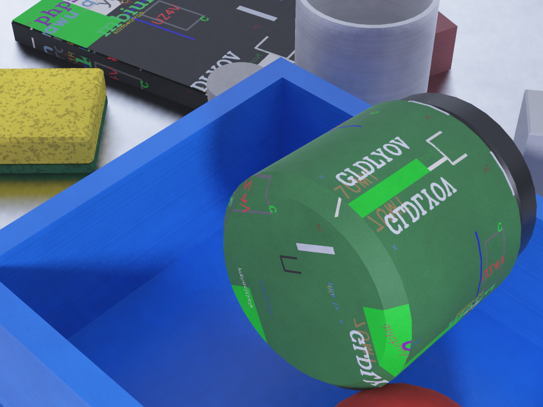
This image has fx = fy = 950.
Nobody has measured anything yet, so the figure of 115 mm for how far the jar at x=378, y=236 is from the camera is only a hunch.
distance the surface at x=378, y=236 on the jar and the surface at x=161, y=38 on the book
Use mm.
Looks like 331 mm.
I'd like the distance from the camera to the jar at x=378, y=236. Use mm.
I'd estimate 311 mm.
